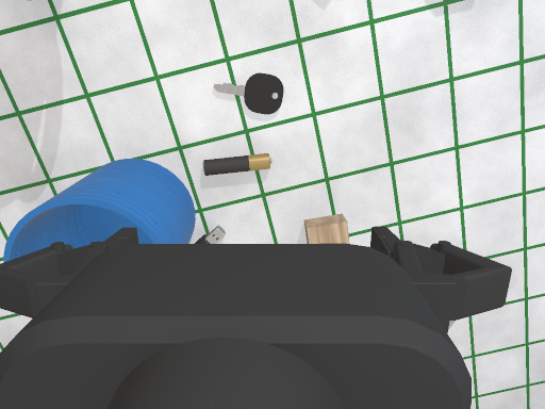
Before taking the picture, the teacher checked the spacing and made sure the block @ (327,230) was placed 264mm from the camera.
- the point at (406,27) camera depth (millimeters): 238
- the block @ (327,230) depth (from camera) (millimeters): 264
